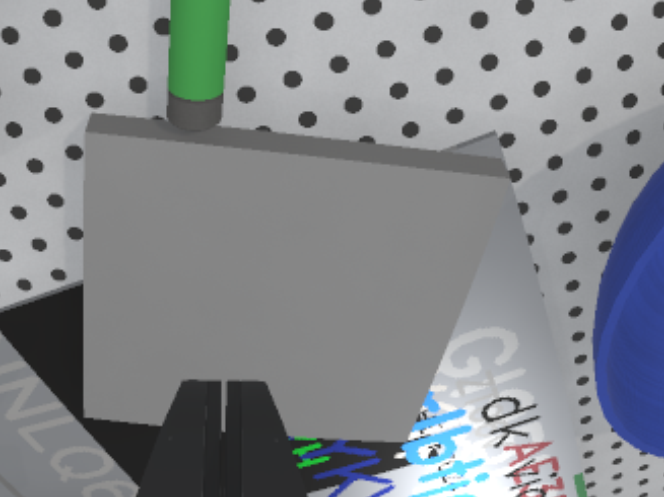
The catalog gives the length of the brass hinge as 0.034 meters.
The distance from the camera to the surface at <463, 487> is 0.307 meters.
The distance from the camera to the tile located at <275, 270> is 0.216 meters.
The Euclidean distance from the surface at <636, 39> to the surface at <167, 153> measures 0.124 meters.
